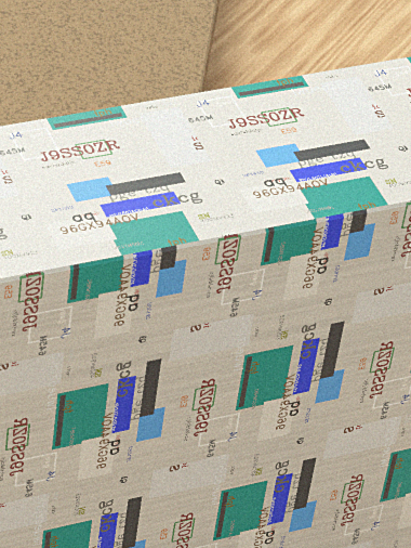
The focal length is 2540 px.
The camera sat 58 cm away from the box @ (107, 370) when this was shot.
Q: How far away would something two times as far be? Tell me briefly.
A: It works out to 116 cm.
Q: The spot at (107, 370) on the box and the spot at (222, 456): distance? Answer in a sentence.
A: Measured in 3D, the distance from the spot at (107, 370) on the box to the spot at (222, 456) is 5 cm.
